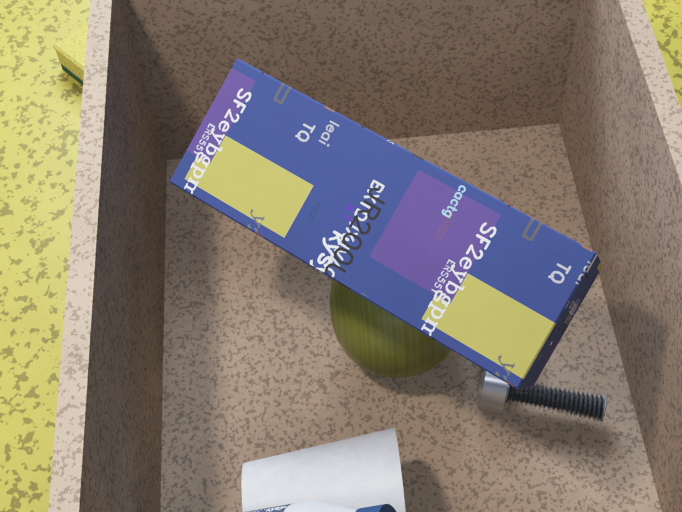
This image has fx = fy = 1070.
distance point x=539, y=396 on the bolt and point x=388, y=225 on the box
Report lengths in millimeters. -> Around 165 millimeters, point to point.
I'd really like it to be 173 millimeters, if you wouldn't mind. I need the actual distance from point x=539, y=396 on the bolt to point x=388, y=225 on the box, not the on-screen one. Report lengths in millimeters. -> The distance is about 165 millimeters.
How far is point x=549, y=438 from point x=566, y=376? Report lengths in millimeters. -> It comes to 43 millimeters.
